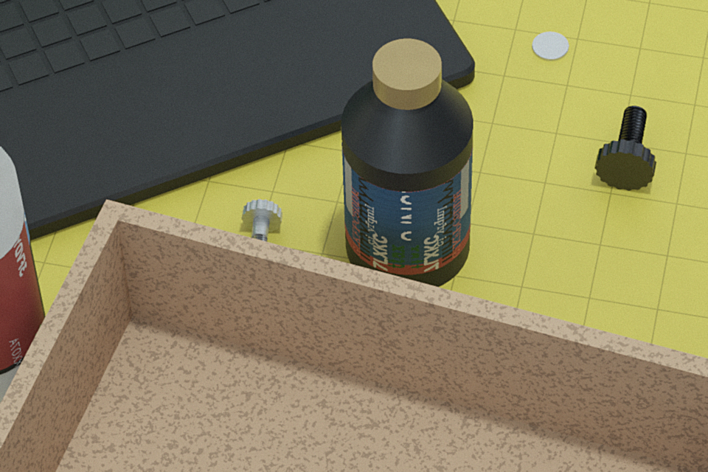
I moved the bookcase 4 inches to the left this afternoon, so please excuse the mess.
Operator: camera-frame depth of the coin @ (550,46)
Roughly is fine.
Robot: 49 inches
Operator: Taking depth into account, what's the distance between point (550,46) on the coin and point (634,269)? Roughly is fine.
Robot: 6 inches
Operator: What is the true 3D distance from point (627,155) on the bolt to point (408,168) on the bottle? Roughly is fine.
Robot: 5 inches
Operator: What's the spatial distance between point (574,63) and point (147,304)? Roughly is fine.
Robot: 10 inches
